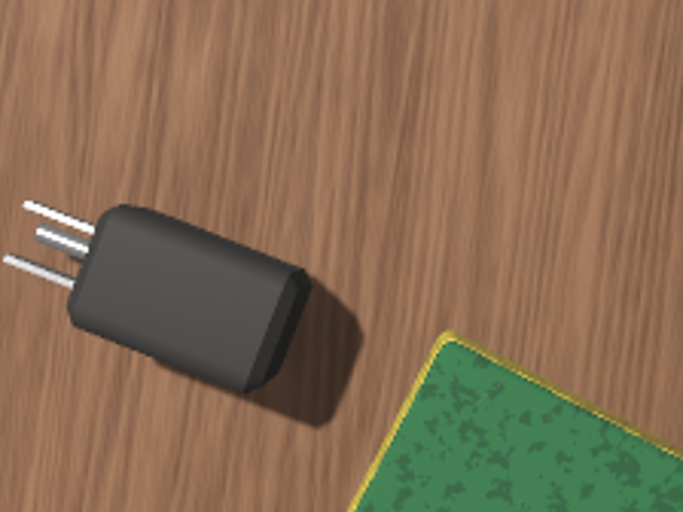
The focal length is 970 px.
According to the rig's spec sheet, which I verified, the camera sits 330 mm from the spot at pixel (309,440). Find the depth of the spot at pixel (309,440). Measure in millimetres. 330 mm
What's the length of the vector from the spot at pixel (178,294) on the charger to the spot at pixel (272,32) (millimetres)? 99 mm
